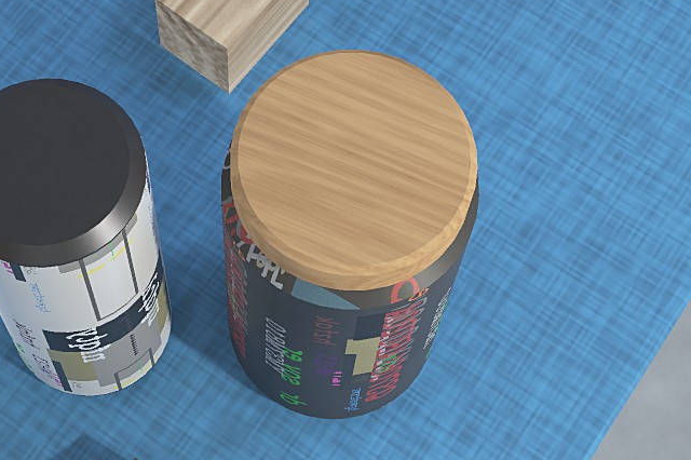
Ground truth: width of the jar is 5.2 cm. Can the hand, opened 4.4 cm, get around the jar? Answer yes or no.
No.
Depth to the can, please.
31.9 cm.
